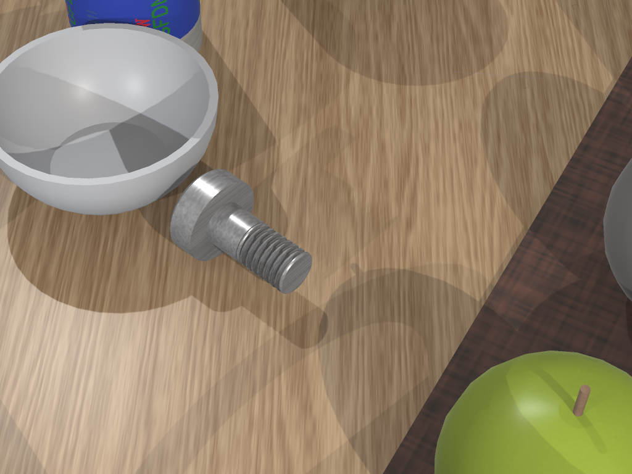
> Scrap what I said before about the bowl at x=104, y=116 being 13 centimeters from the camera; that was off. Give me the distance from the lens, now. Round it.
~43 centimeters
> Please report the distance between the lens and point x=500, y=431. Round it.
~29 centimeters
